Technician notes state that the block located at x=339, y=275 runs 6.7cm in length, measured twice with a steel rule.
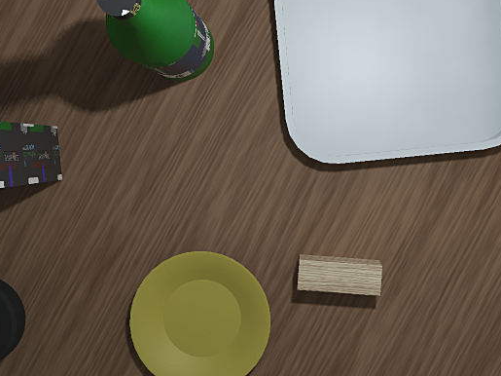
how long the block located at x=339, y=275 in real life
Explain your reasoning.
Real size ≈ 6.7 cm (from the question)
So the length is 6.7 cm.
